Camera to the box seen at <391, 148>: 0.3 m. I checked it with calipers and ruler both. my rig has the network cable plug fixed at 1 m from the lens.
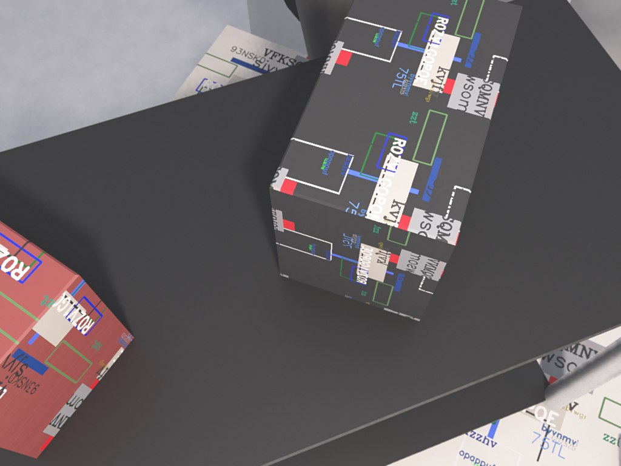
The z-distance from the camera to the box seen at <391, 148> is 0.3 m.
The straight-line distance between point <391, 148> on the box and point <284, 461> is 0.5 m.
